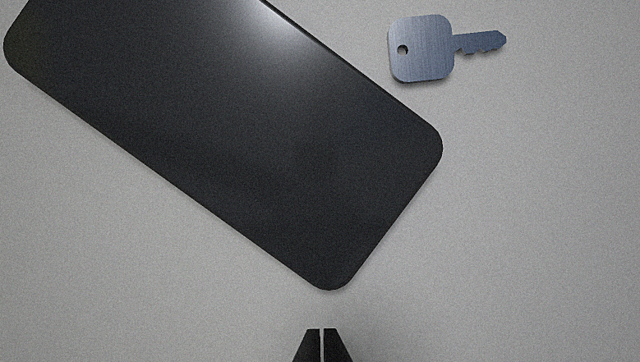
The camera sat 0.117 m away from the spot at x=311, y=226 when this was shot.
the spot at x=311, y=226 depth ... 0.117 m
